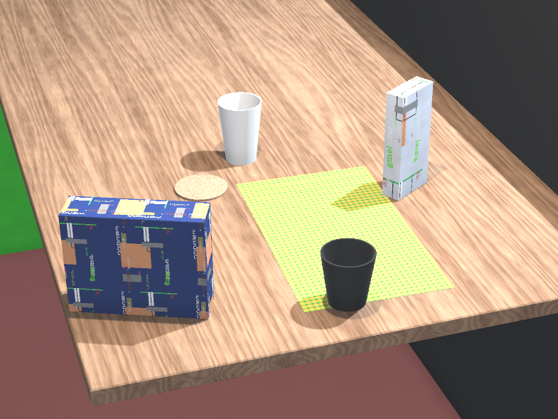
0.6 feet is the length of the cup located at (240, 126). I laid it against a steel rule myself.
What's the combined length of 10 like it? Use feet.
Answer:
6
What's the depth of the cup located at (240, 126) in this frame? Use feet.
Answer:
9.8
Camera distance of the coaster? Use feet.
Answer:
9.7
